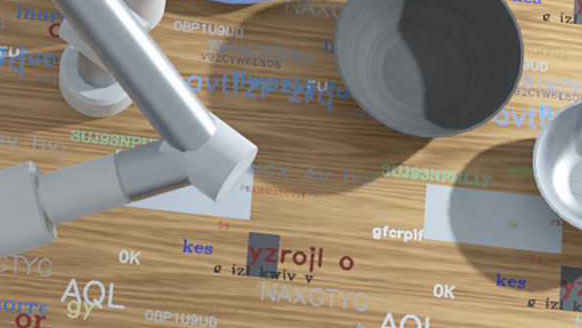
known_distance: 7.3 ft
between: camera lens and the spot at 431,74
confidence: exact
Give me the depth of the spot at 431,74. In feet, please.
7.3 ft
